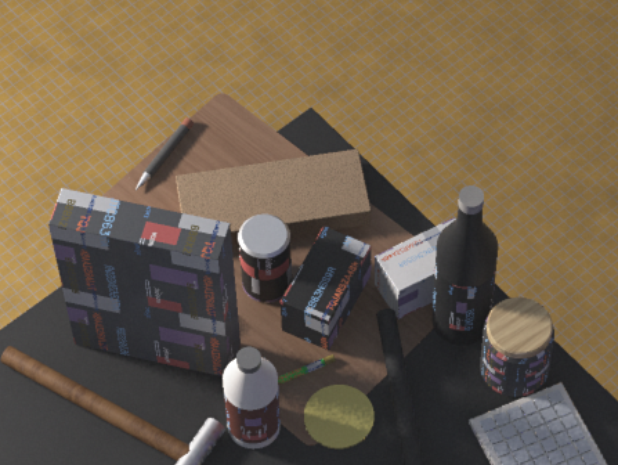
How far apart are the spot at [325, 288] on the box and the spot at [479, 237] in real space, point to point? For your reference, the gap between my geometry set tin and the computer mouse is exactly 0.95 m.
It comes to 0.24 m.
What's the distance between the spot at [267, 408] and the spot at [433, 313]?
About 0.28 m, straight-line.
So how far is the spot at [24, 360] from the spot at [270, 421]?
~0.34 m
